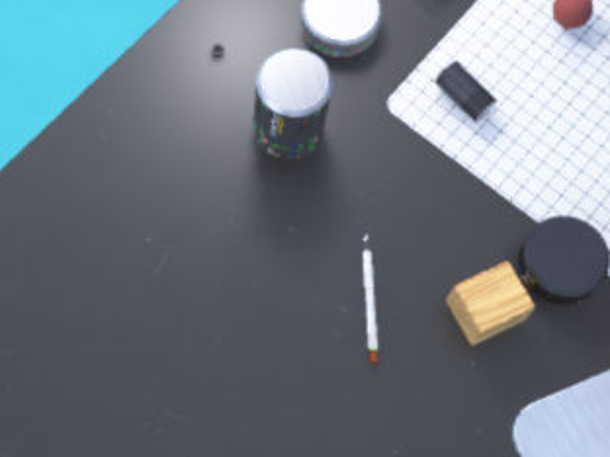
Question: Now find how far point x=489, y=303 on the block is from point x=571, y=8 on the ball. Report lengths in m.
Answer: Approx. 0.35 m.

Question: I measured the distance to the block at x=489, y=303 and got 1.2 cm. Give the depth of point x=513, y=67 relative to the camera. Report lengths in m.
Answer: Approx. 1.35 m.

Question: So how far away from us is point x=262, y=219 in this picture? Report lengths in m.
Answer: Approx. 1.27 m.

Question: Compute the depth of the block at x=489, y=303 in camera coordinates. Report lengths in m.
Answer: That 1.2 cm doesn't fit this picture. I'd estimate 1.2 m.

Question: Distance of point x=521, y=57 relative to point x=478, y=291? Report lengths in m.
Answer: Approx. 0.29 m.

